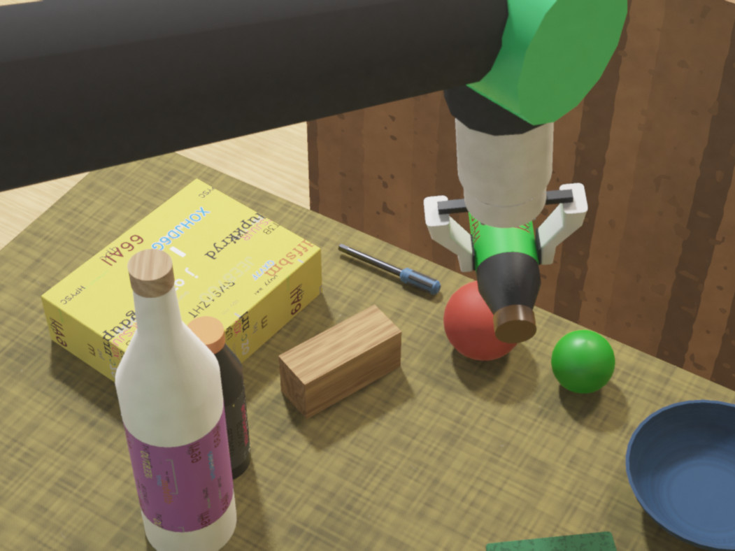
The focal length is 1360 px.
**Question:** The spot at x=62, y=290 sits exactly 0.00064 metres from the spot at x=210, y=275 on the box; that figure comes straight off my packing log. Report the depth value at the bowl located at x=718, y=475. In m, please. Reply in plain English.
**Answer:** Somewhere near 1.152 metres.

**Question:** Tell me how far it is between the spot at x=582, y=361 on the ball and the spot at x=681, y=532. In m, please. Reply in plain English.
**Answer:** About 0.169 metres.

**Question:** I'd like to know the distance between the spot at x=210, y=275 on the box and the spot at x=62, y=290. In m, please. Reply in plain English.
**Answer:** About 0.134 metres, going by the photo. Is 0.00064 metres a typo?

